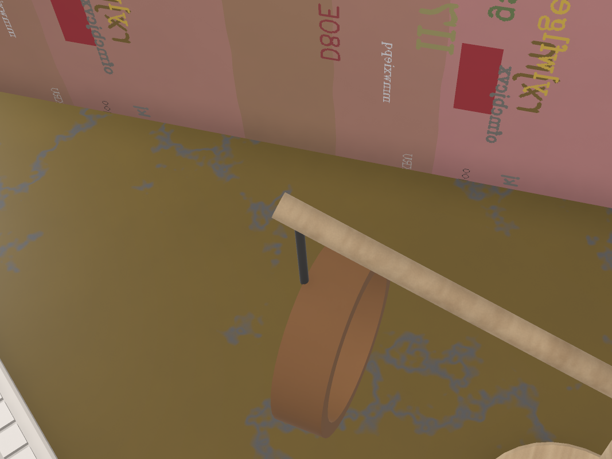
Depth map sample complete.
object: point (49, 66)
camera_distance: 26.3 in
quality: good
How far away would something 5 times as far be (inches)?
131.5
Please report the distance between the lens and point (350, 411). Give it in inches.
20.6
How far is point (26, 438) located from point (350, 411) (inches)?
8.1
